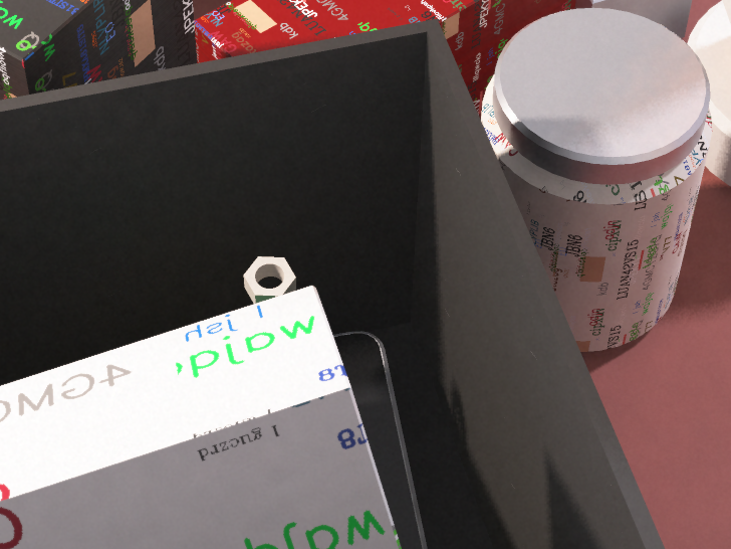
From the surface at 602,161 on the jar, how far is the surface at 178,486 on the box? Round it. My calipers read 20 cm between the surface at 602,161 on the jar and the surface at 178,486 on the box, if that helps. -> It's 20 cm.
